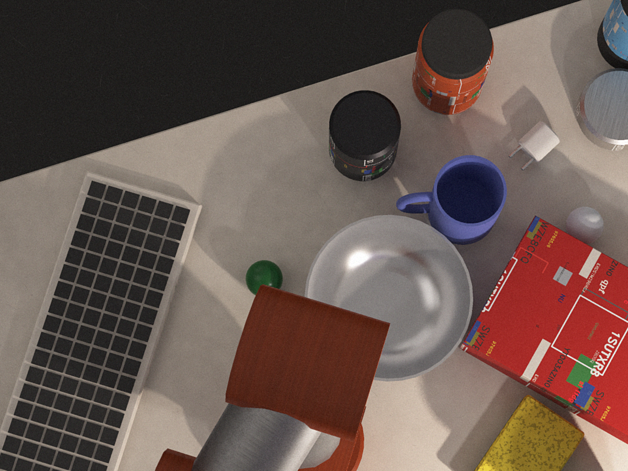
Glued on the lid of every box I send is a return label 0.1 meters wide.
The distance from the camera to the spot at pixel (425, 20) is 2.55 meters.
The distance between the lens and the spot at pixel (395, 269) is 1.84 meters.
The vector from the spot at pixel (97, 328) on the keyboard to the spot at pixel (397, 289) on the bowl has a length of 0.32 meters.
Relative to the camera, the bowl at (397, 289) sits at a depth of 1.84 meters.
